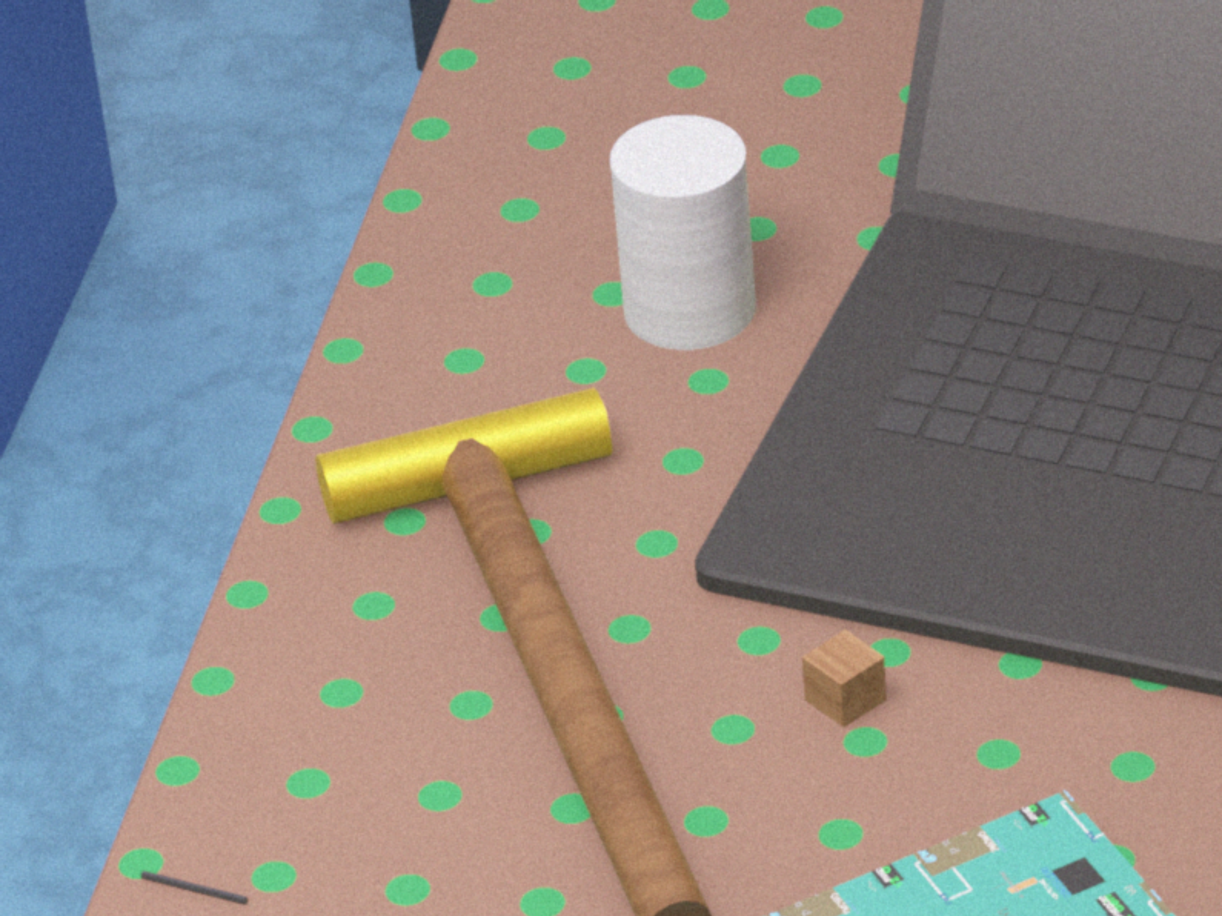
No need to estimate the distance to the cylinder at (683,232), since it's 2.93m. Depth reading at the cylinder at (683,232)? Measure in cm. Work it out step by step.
Distance = 293.0 cm (given)
No estimate is needed, so the answer is 293.0 cm.
